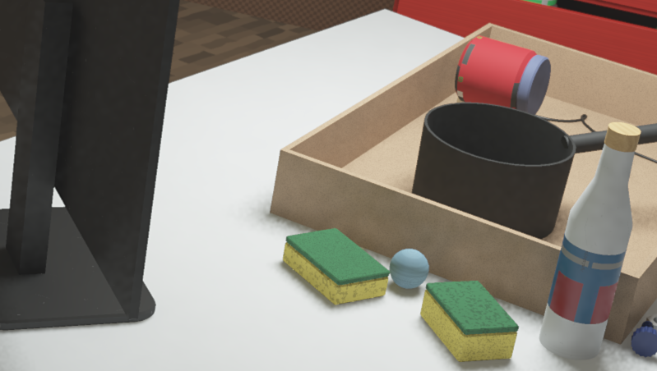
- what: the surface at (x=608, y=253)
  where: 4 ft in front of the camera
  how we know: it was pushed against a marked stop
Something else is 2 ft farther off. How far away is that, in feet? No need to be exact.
6 ft.

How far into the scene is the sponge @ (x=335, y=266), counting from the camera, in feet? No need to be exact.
~4 ft.

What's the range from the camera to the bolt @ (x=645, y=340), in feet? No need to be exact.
~4 ft.

